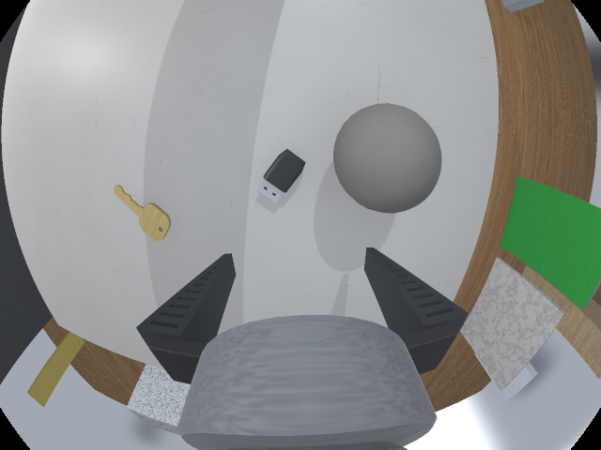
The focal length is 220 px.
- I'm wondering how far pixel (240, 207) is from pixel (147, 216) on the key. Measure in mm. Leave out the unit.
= 73
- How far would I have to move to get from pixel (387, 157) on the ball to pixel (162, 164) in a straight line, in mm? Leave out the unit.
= 136
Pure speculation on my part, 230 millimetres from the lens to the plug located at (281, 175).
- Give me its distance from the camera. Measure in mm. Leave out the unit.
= 122
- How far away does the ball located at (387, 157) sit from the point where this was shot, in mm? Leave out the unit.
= 78
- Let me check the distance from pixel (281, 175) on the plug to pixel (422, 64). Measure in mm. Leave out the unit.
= 127
